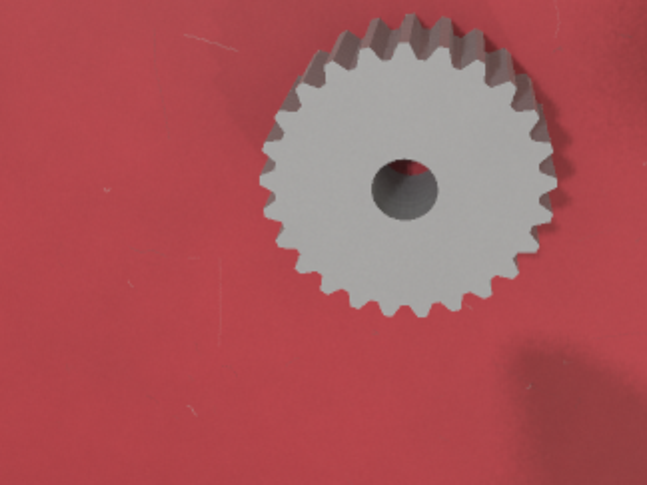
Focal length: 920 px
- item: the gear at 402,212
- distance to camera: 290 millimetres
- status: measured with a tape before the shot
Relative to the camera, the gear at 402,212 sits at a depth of 290 millimetres.
